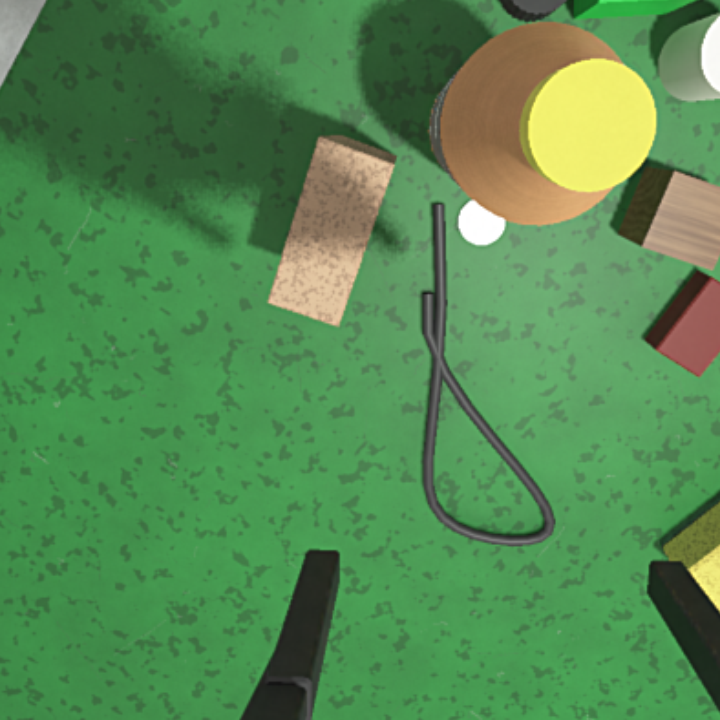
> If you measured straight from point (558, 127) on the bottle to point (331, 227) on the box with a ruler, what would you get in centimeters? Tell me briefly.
About 13.6 centimetres apart.
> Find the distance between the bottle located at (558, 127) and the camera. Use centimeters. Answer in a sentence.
The camera is 14.5 centimetres from the bottle located at (558, 127).
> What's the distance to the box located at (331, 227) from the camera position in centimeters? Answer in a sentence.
I'd say 26.7 centimetres.
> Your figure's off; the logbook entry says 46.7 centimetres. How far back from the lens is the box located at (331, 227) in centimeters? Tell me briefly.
From what you told me, 46.7 centimetres.
